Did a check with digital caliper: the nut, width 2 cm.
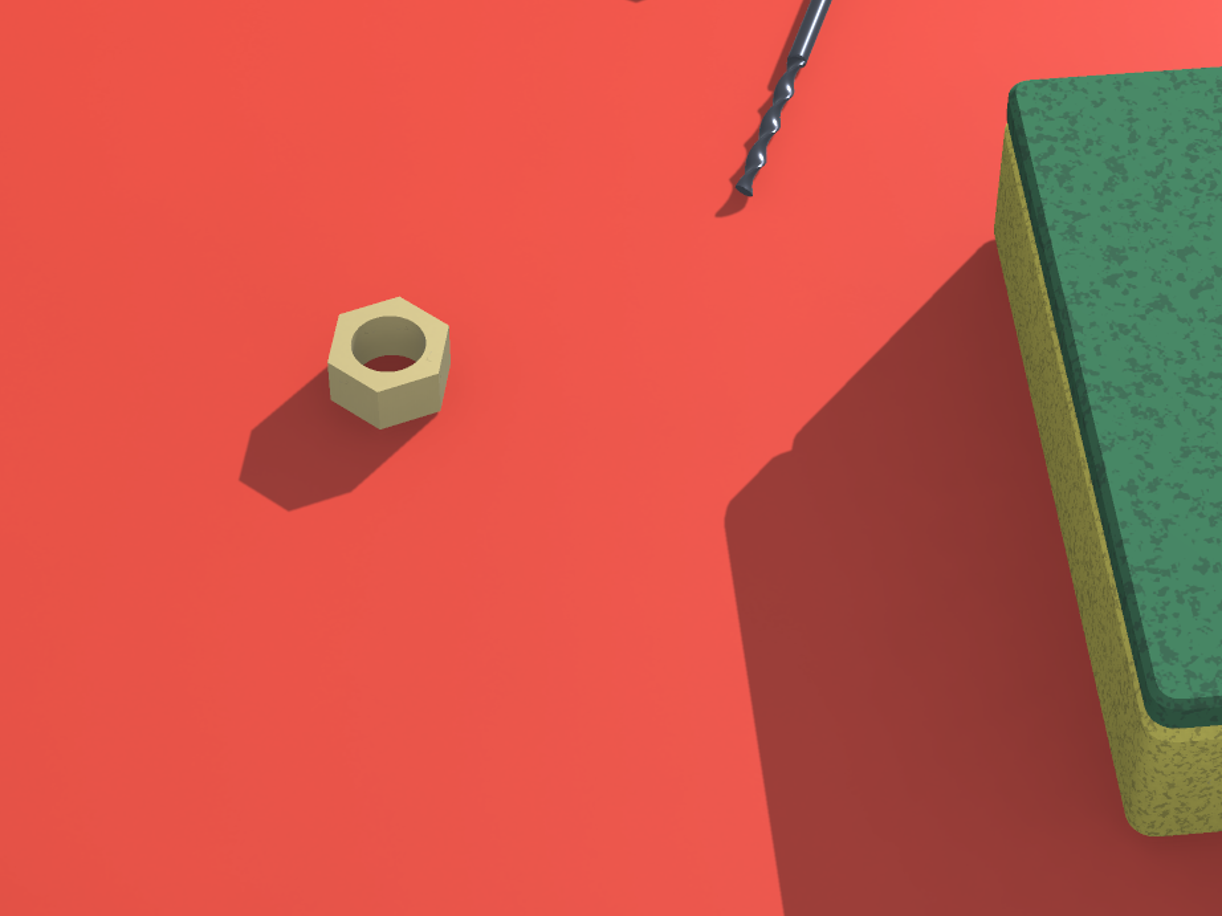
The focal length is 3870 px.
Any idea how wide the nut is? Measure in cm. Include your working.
Actual size = 2.0 cm (from the question)
Answer: 2.0 cm
